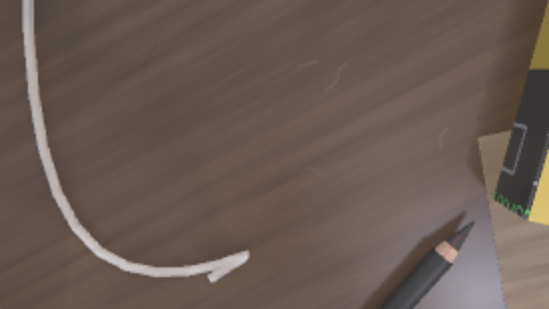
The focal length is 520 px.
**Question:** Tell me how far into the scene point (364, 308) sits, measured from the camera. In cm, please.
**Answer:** 20.3 cm

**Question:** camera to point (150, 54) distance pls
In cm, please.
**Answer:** 19 cm

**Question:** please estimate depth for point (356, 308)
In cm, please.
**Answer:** 20.3 cm

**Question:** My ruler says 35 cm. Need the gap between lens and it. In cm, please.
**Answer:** 35 cm

